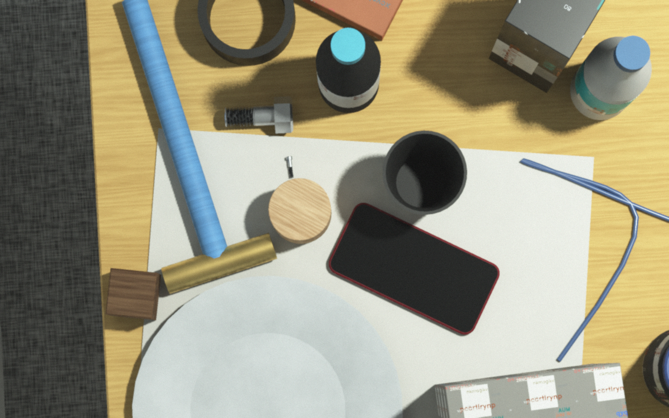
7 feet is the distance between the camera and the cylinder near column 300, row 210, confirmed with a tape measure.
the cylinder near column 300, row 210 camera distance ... 7 feet
